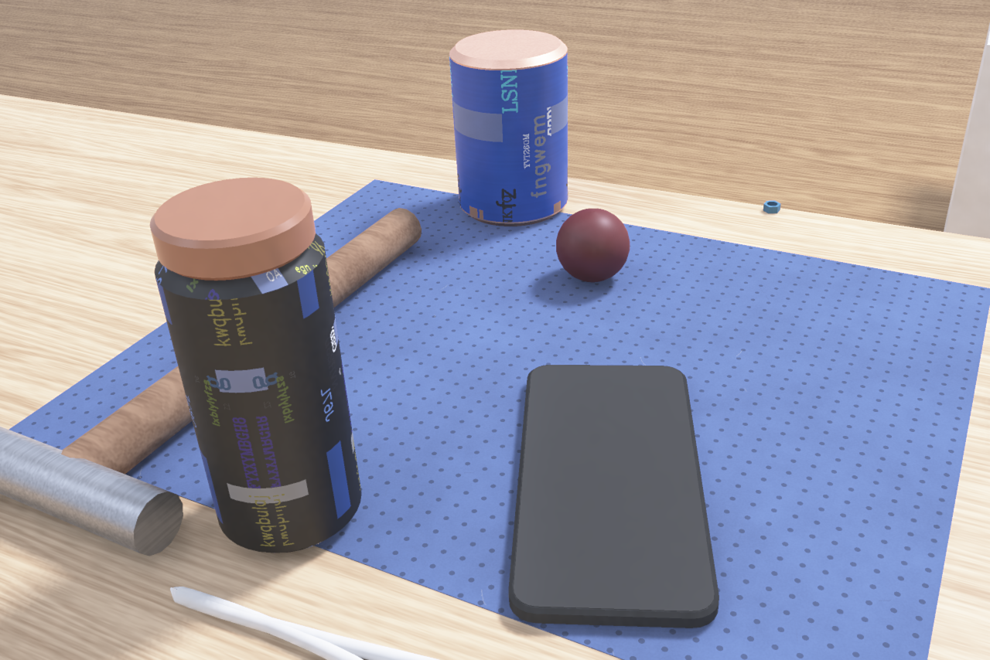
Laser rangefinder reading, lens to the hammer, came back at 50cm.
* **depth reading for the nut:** 72.3cm
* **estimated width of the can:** 8.1cm
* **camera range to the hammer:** 50cm
